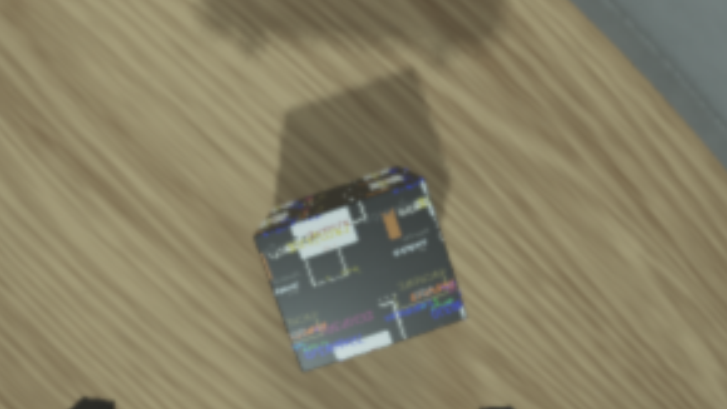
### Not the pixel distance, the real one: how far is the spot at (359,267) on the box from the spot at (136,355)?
17.3 centimeters

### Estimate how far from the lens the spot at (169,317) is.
34.7 centimeters

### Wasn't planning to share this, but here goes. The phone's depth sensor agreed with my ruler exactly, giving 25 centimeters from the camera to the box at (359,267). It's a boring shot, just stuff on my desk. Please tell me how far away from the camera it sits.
25 centimeters

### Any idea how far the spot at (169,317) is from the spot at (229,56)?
14.9 centimeters

